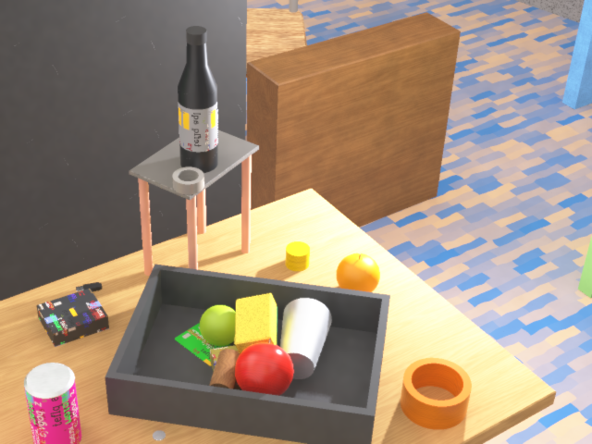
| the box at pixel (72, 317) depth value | 1.6 metres. |
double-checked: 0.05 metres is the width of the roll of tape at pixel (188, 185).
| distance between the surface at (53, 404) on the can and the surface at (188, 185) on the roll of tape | 0.42 metres. |
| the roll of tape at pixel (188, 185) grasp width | 0.05 metres. |
